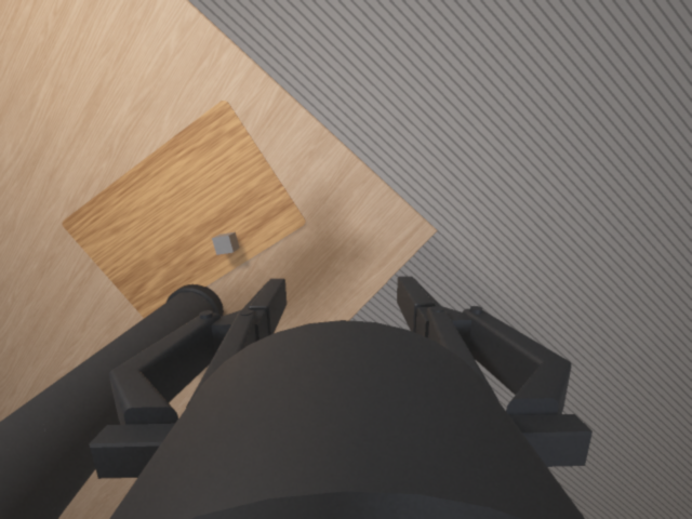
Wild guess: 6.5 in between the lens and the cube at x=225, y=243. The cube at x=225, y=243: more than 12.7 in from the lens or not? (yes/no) Yes
